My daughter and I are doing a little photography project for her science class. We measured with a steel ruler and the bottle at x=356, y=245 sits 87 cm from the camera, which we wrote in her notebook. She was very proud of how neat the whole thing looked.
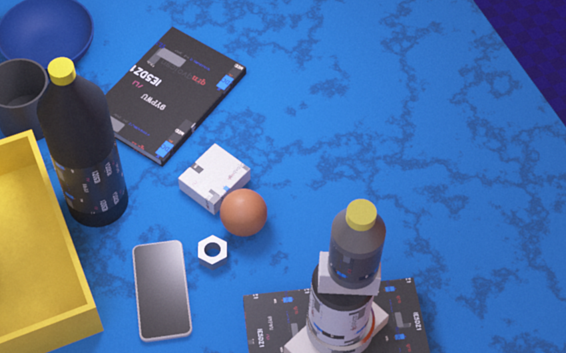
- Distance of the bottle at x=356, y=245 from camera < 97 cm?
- Yes
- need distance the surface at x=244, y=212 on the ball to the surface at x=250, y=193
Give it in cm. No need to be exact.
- 3 cm
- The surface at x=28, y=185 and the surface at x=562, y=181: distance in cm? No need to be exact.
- 68 cm
